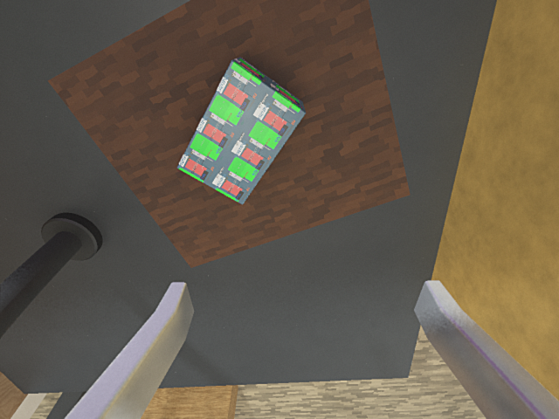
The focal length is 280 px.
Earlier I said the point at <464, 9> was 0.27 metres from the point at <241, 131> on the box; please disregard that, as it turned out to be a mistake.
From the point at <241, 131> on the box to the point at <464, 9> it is 0.29 metres.
